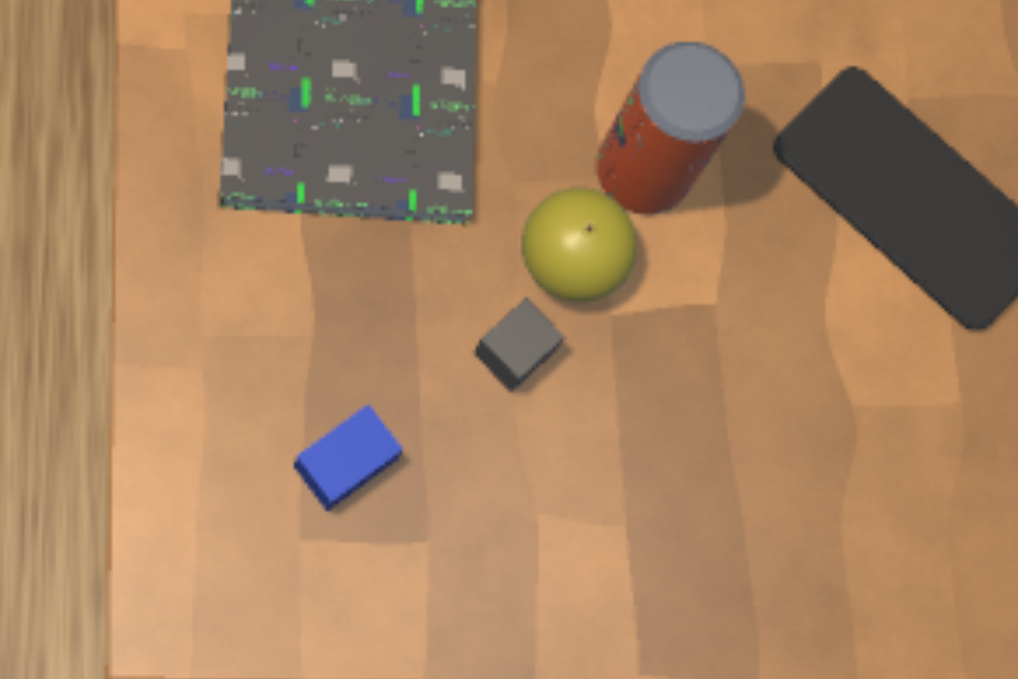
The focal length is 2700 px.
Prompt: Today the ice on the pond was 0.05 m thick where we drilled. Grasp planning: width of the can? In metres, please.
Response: approx. 0.05 m

